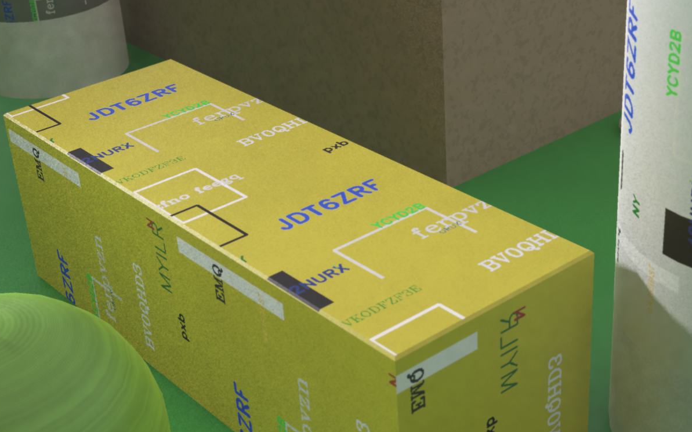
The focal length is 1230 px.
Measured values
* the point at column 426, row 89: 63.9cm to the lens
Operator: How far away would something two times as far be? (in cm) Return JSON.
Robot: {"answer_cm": 127.8}
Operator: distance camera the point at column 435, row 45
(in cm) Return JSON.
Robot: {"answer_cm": 62.1}
